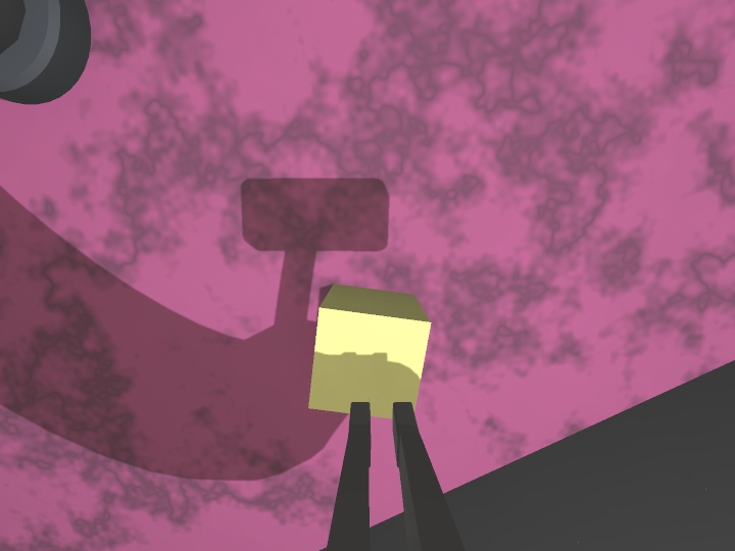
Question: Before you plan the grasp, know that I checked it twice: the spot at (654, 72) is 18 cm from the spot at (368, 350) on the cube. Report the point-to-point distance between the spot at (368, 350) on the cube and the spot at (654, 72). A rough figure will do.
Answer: No need to estimate: it's 18 cm.

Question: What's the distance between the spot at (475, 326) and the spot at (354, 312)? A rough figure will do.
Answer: It comes to 8 cm.

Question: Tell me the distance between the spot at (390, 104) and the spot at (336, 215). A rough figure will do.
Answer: I get 6 cm.

